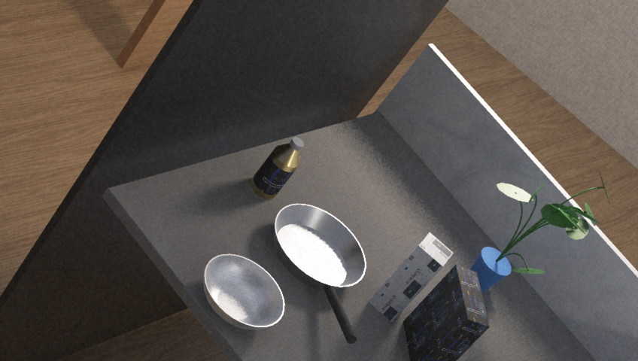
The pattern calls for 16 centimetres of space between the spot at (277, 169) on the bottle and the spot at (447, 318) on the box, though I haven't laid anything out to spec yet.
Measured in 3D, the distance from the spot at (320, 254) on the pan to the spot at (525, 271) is 49 centimetres.
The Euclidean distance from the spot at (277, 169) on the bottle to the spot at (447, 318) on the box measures 51 centimetres.
